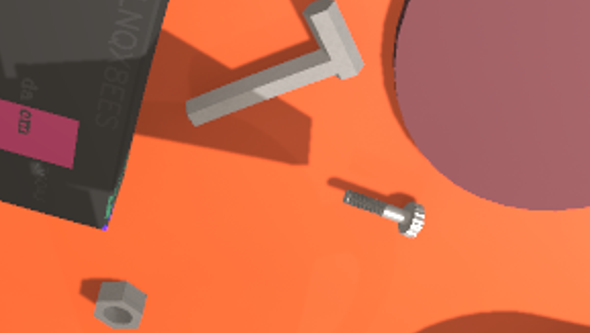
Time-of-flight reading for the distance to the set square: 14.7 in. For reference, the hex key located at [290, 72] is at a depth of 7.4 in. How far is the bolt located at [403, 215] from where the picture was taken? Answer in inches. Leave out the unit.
8.9
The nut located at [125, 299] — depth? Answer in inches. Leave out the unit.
10.5
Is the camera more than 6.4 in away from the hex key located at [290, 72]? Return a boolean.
True
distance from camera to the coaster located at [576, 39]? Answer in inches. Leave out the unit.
7
